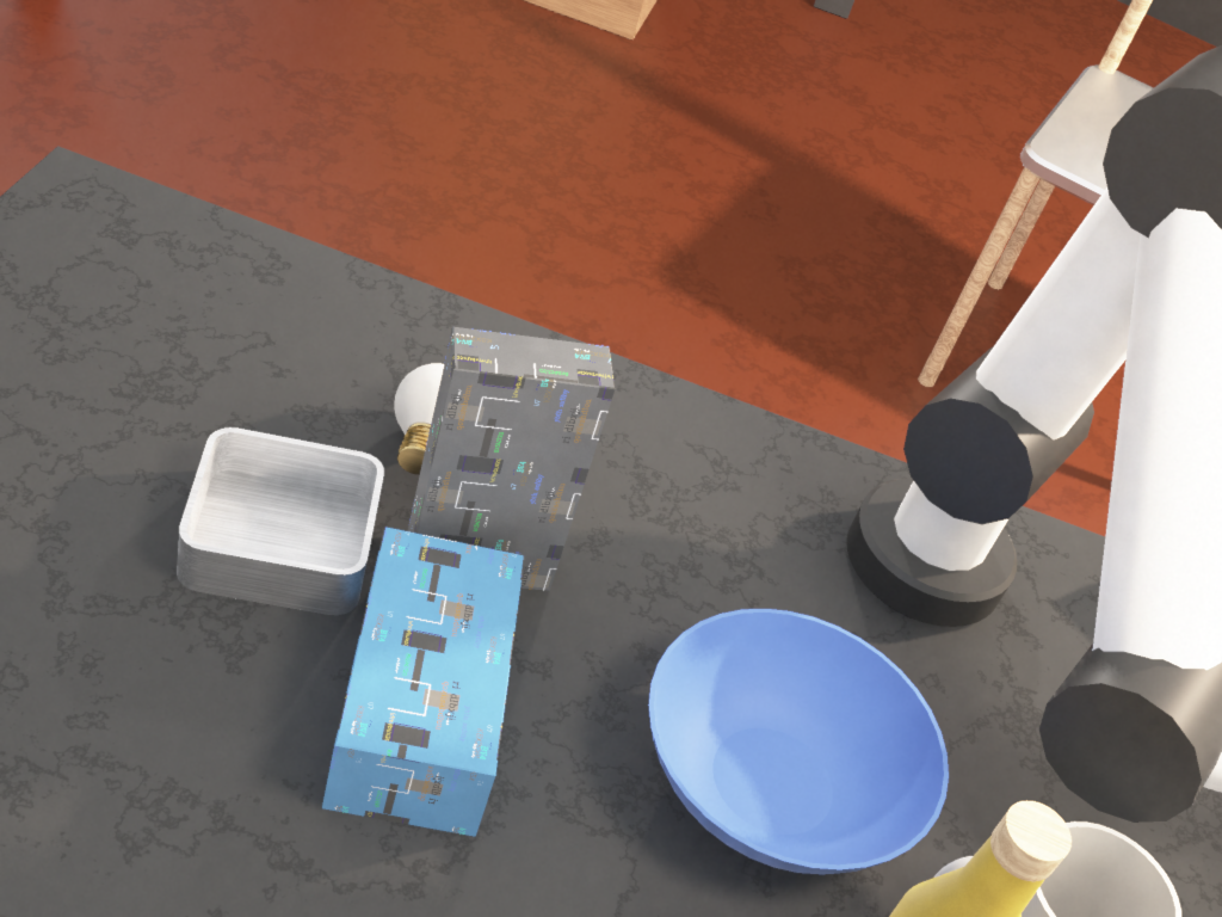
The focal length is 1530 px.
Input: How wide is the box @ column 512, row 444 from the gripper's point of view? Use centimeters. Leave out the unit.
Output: 9.9
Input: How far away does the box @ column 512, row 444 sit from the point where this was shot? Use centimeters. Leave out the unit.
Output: 91.3
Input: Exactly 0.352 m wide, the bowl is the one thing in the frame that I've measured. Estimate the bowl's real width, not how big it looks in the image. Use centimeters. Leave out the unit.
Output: 35.2
